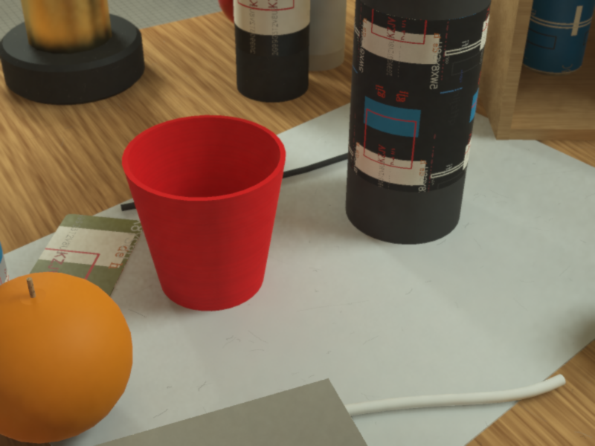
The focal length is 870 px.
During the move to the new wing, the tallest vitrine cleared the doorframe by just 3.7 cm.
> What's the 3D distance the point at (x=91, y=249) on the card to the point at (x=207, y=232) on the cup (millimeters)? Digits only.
122
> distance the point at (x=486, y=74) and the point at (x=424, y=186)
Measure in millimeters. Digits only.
204
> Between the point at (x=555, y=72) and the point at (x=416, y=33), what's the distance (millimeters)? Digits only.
291
